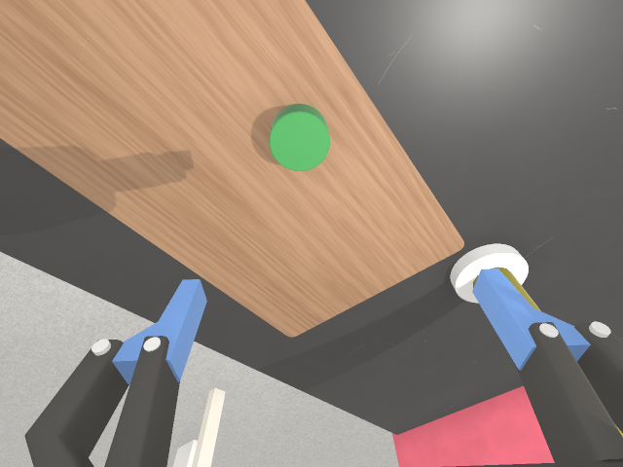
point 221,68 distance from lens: 10.5 inches
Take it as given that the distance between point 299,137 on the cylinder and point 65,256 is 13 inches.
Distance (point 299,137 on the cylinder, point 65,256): 13 inches
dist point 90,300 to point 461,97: 72.3 inches
